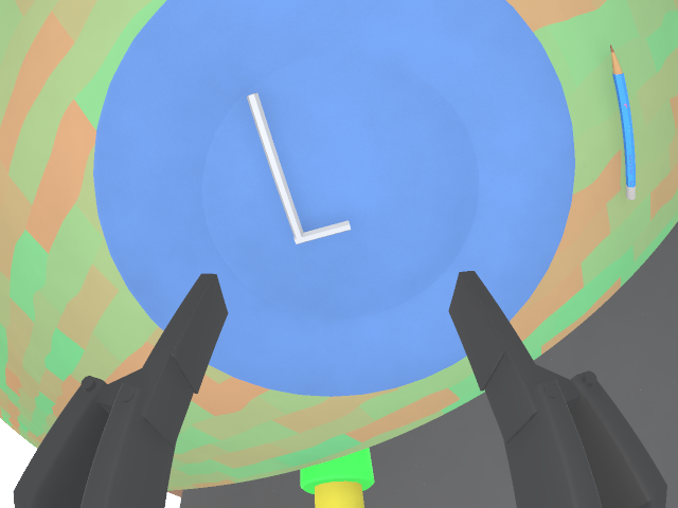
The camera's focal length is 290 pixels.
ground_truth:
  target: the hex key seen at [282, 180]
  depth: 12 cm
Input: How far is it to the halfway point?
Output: 6 cm.
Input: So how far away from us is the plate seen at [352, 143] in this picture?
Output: 11.9 cm.
